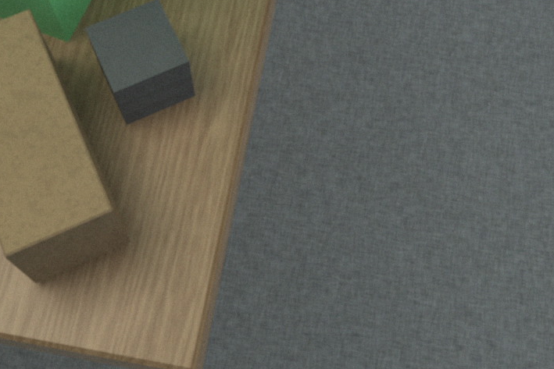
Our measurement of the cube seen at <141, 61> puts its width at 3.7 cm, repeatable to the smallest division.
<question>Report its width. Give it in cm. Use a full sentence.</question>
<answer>The width across the cube seen at <141, 61> works out to 3.7cm.</answer>
